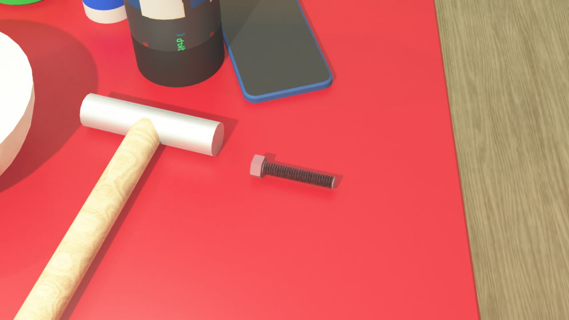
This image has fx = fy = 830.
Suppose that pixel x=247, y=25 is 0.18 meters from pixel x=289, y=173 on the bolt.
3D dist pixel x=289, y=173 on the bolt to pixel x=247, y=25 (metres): 0.18
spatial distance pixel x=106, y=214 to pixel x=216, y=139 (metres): 0.105
